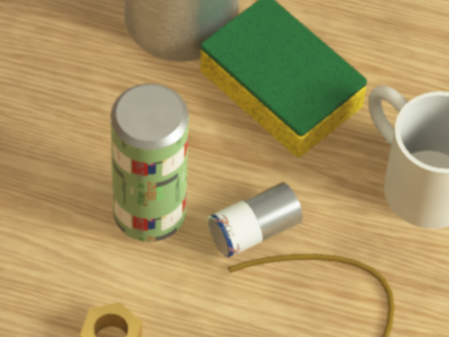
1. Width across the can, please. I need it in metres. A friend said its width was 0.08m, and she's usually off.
My estimate is 0.05m.
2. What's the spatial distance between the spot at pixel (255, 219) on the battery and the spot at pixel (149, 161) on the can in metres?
~0.11m
